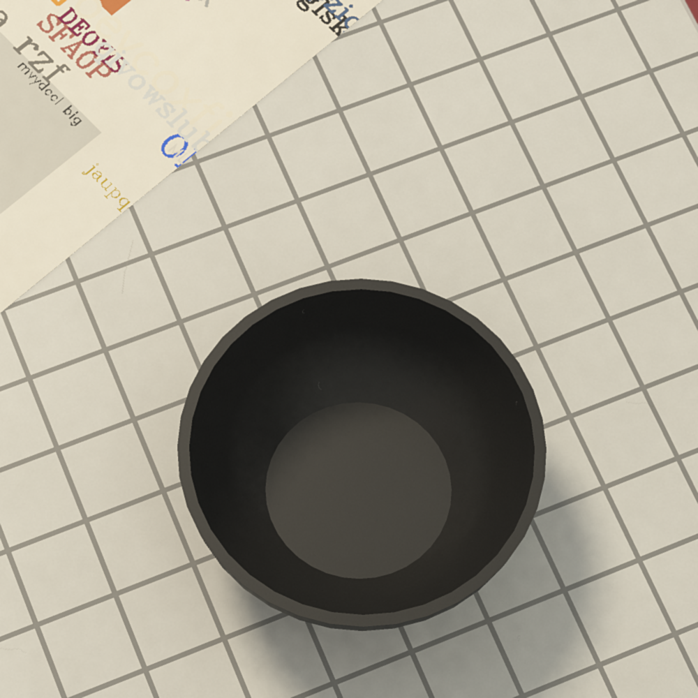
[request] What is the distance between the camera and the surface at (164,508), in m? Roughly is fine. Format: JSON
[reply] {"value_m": 0.65}
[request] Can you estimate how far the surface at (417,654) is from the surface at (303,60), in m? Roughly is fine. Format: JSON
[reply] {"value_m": 0.18}
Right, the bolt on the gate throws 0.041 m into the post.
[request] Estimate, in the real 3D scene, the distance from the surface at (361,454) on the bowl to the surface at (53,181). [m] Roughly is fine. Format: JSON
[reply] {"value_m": 0.12}
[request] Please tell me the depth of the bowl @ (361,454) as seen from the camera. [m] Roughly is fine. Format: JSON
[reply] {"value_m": 0.66}
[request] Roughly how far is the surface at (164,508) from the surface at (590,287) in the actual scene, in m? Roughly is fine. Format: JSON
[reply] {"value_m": 0.13}
